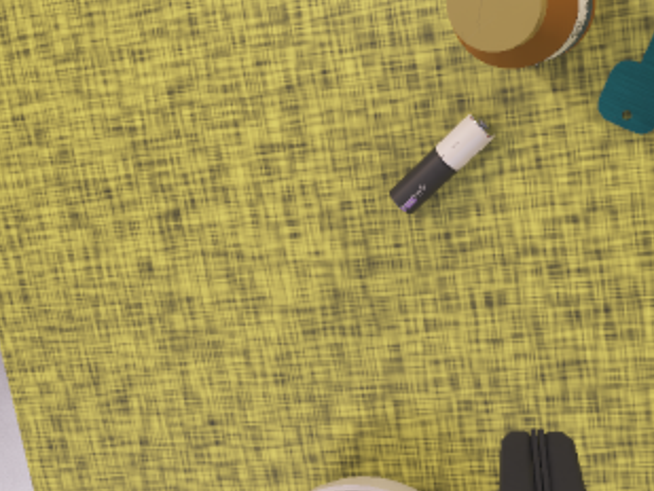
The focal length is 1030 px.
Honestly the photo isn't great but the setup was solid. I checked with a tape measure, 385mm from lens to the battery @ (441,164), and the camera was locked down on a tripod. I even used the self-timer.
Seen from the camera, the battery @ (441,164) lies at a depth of 385mm.
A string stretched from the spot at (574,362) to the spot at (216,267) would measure 153mm.
